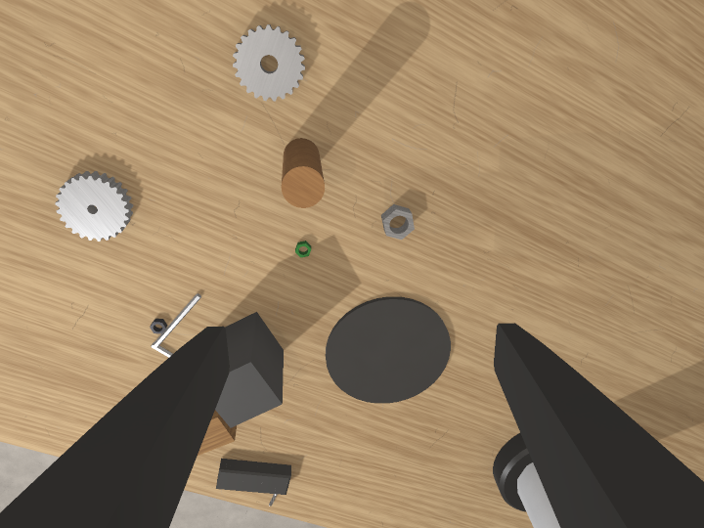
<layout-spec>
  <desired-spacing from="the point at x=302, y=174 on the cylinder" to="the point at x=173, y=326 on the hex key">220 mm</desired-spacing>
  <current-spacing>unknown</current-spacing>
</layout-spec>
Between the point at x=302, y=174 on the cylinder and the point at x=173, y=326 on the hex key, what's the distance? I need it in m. 0.167 m
